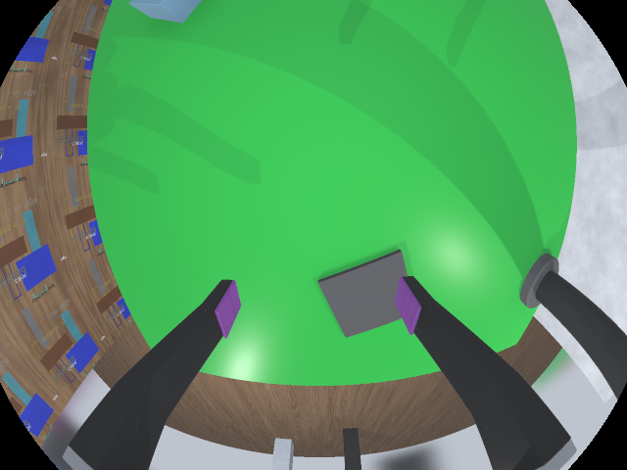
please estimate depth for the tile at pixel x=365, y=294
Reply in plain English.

I'd estimate 7.9 inches.

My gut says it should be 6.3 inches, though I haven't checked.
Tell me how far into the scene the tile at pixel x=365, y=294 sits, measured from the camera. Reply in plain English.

Depth: 7.9 inches.

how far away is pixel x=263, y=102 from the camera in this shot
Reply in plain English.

Around 5.8 inches.

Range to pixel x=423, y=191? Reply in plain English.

6.7 inches.

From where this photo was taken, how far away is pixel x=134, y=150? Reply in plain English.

Around 6.2 inches.

